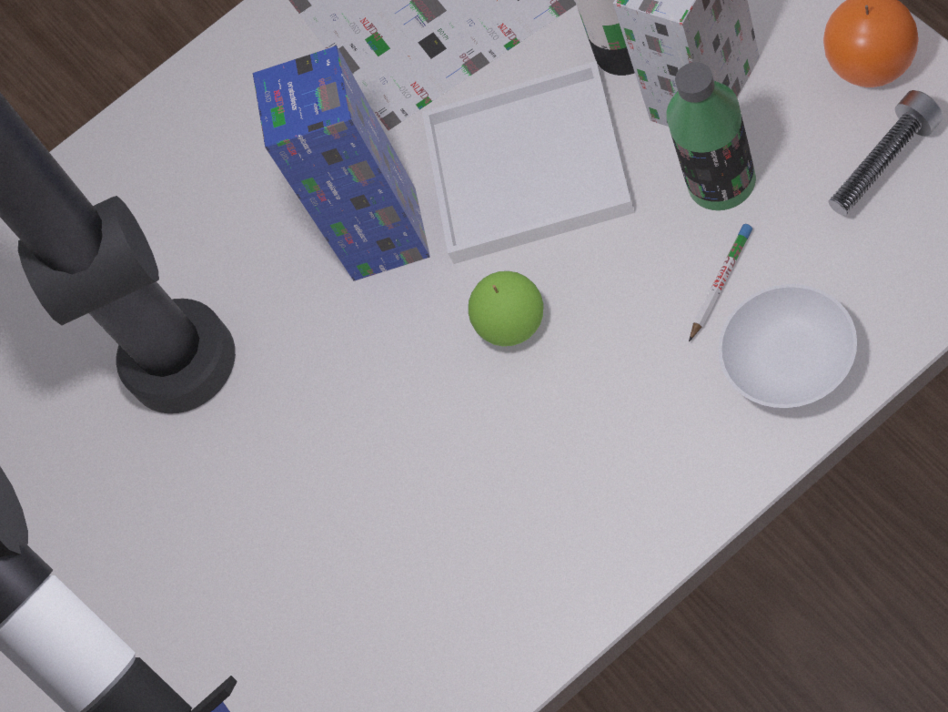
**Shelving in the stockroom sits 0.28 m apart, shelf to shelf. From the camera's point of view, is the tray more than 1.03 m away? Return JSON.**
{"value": true}

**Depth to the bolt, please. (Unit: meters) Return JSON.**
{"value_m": 1.53}

